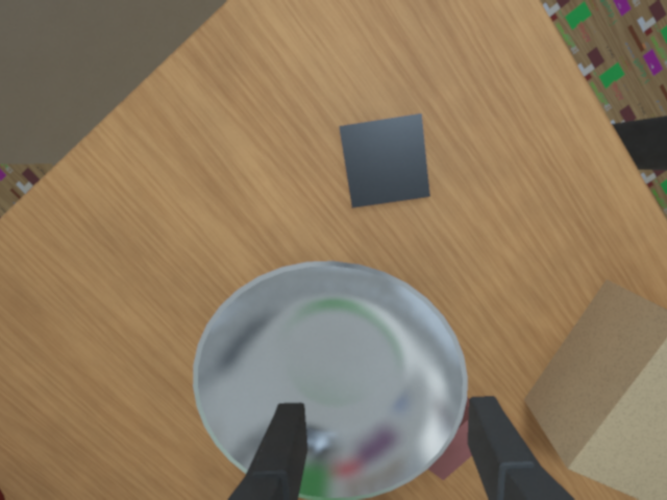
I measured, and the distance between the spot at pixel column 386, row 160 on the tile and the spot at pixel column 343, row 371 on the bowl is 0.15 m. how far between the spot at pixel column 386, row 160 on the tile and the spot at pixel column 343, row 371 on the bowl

The straight-line distance between the spot at pixel column 386, row 160 on the tile and the spot at pixel column 343, row 371 on the bowl is 0.15 m.

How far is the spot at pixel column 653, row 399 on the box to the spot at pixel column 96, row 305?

Taking depth into account, the spot at pixel column 653, row 399 on the box and the spot at pixel column 96, row 305 are 0.353 m apart.

